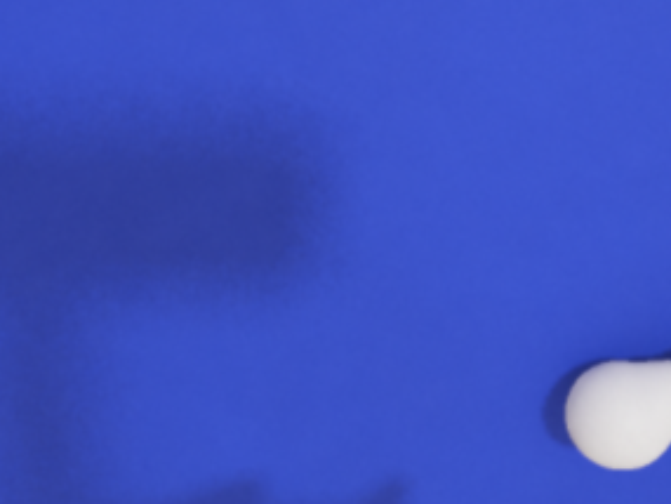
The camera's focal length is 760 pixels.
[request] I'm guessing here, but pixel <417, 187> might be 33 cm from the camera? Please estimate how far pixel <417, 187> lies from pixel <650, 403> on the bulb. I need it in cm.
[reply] Approx. 6.8 cm.
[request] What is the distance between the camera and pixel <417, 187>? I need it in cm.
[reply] Approx. 15.5 cm.
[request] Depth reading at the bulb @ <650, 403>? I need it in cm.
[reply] Approx. 15.6 cm.
